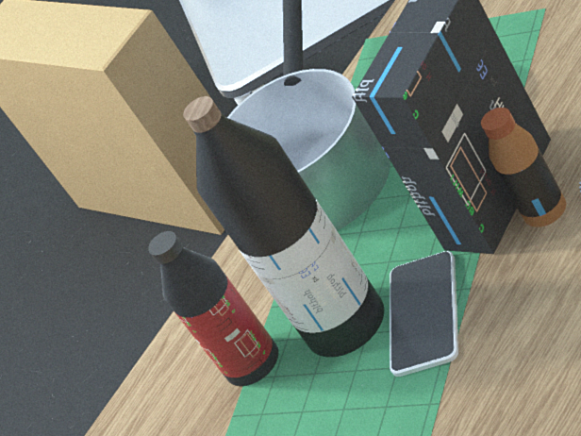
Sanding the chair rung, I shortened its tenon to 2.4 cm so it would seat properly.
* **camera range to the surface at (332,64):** 380 cm
